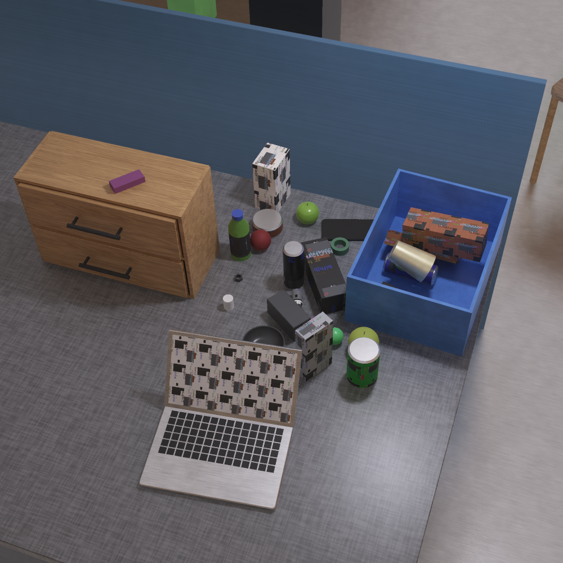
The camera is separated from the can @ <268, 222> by 2.36 metres.
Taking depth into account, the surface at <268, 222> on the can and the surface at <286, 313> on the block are 0.34 metres apart.
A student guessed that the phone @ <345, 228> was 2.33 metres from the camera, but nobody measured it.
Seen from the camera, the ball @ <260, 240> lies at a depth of 2.3 metres.
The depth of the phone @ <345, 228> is 2.38 metres.
